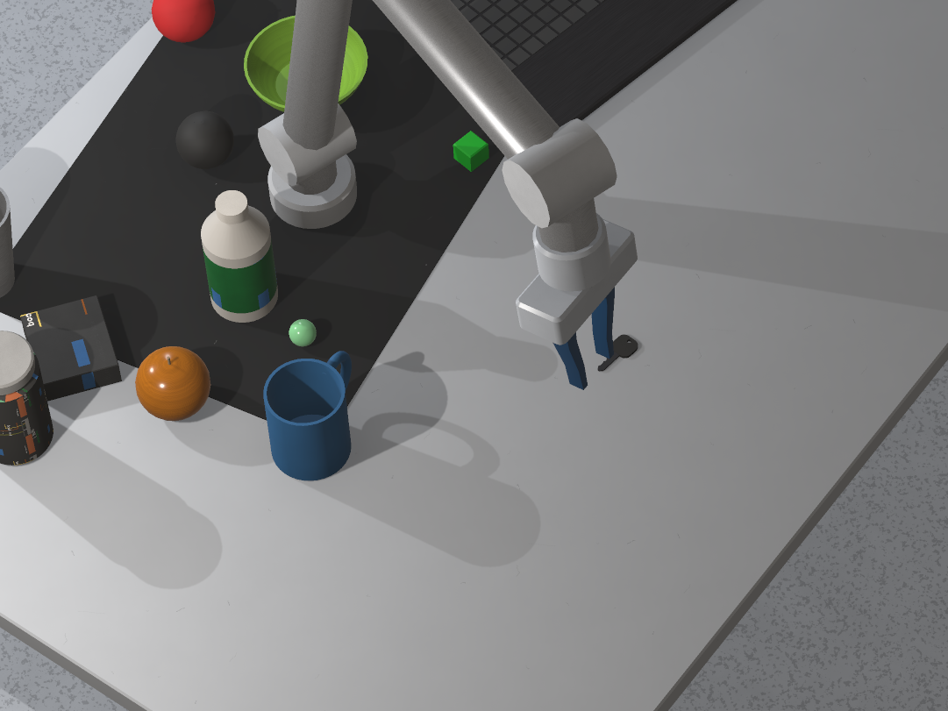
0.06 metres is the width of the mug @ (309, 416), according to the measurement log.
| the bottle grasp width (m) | 0.05 |
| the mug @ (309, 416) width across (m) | 0.06 |
